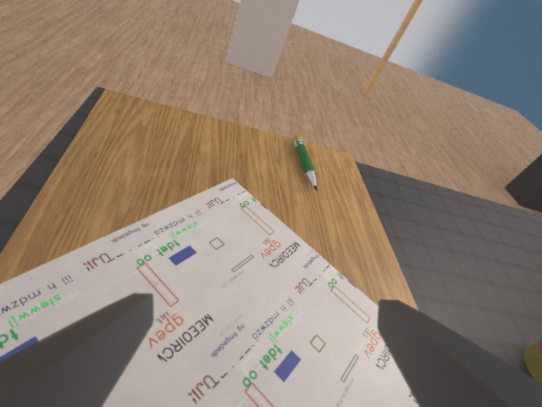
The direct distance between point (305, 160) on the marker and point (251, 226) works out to 0.12 m.
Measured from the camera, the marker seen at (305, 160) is 0.356 m away.
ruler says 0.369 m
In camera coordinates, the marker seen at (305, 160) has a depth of 0.369 m.
